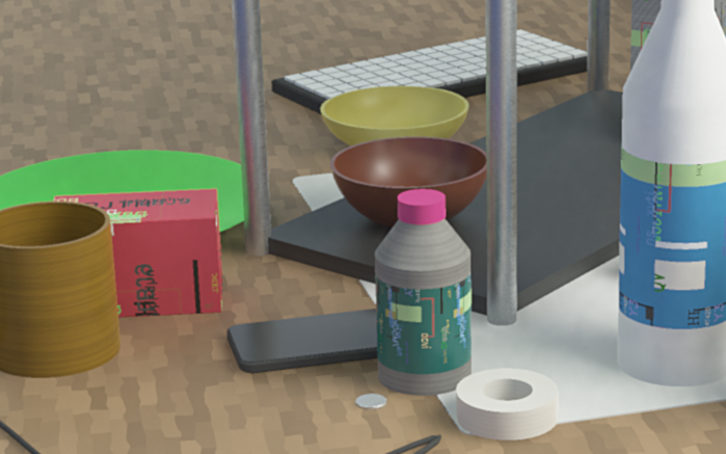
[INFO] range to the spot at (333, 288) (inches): 56
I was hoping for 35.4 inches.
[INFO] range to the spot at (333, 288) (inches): 56
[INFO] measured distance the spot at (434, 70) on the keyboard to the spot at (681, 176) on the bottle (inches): 28.2
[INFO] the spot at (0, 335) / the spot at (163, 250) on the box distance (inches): 5.4
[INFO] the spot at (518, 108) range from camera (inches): 71.8
